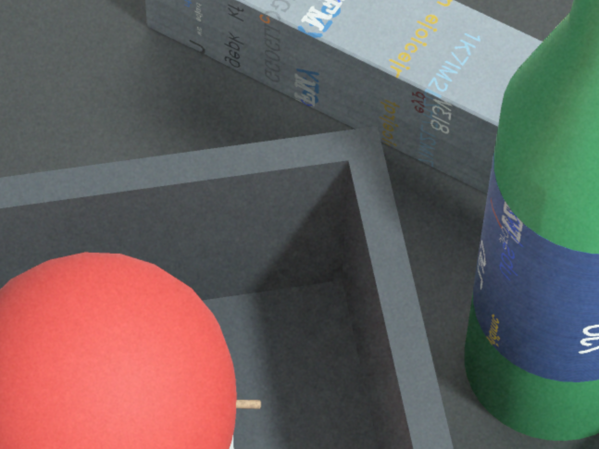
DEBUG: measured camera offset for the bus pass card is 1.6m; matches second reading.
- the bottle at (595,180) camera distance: 0.59m
